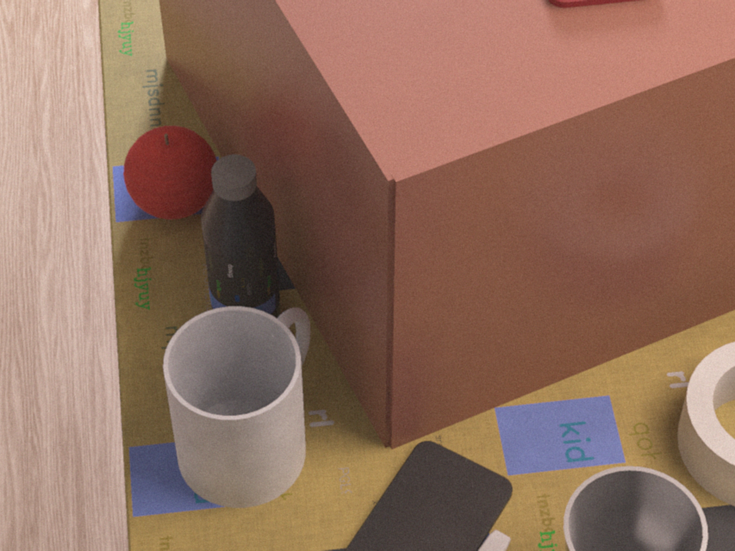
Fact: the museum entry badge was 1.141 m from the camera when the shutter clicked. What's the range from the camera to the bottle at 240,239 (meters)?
1.284 m

